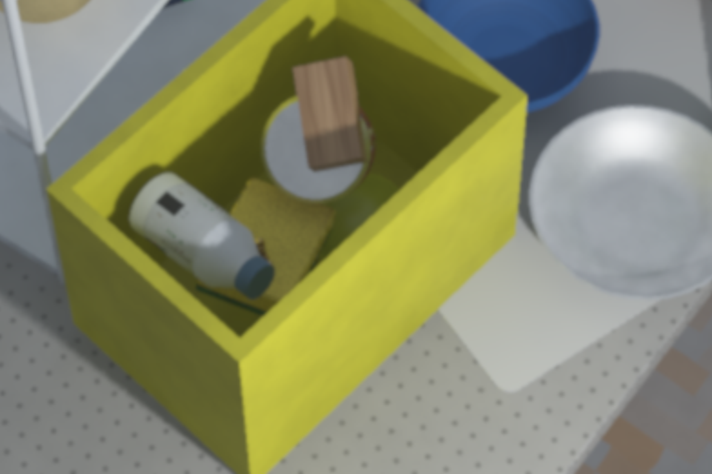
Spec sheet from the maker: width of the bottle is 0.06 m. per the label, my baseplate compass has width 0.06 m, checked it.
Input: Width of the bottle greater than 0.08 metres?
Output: No
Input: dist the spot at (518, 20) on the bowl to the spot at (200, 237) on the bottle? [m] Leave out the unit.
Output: 0.54
